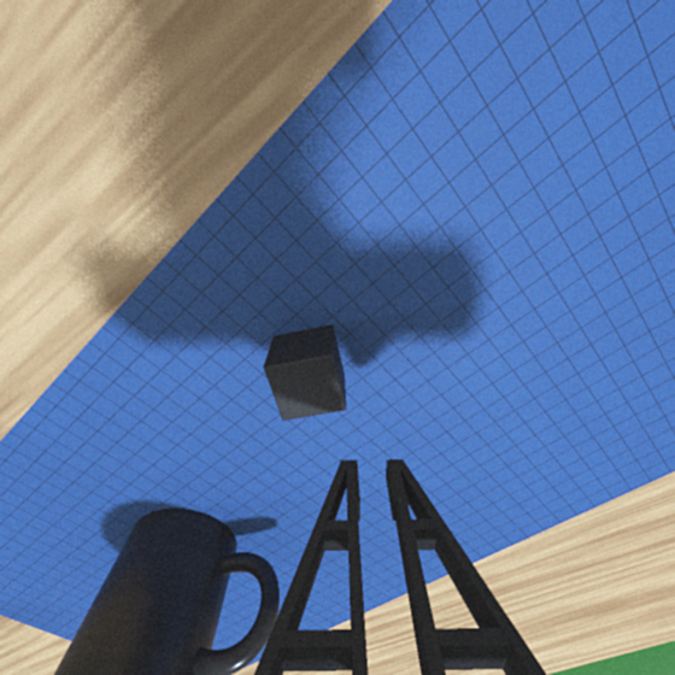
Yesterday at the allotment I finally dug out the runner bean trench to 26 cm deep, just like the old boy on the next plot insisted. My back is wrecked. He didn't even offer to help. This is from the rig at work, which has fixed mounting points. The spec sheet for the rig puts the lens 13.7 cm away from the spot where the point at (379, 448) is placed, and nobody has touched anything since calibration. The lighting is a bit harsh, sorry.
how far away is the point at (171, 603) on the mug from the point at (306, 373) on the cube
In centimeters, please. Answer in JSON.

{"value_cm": 10.3}

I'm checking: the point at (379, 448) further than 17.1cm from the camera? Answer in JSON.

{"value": false}

